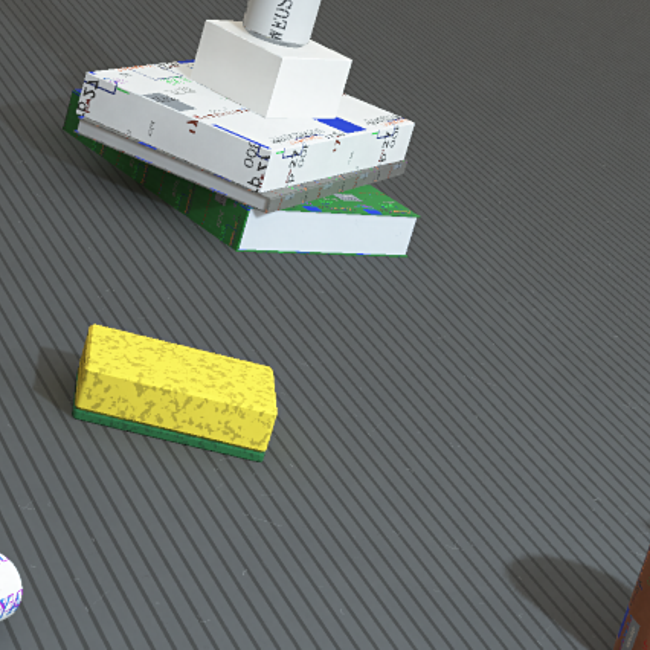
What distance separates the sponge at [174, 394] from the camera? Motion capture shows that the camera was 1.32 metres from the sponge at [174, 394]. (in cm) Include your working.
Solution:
Depth ≈ 132.0 cm (as stated)
Answer: 132.0 cm
